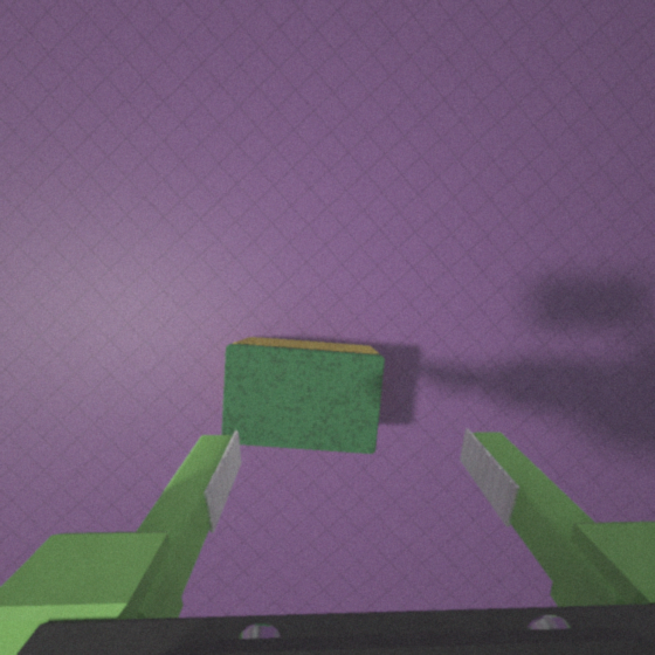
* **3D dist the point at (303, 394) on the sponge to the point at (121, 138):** 8.6 inches
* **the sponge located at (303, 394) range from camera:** 5.7 inches
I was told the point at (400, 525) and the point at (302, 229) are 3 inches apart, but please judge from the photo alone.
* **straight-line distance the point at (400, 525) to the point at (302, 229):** 9.5 inches
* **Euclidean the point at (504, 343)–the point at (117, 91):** 13 inches
